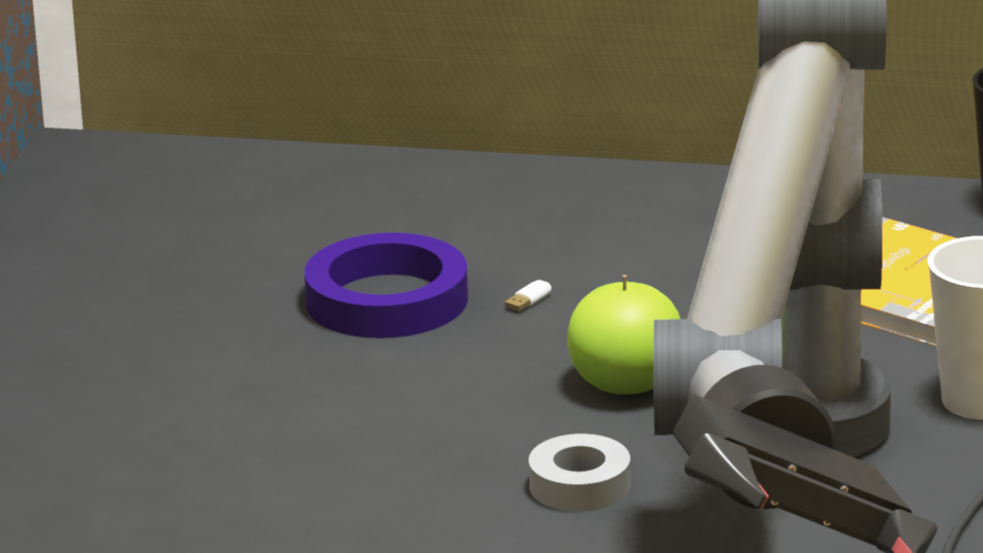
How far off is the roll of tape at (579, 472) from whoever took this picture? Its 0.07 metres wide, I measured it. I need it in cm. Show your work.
Physical span = 7.0 cm (your figure)
Edges: (529, 472), (629, 472)
Span in pixels = 629 - 529 = 100 px
Focal length ~ 3830 px
Depth = focal length * physical span / span in pixels = 3830 * 7.0 / 100 = 268.1 cm
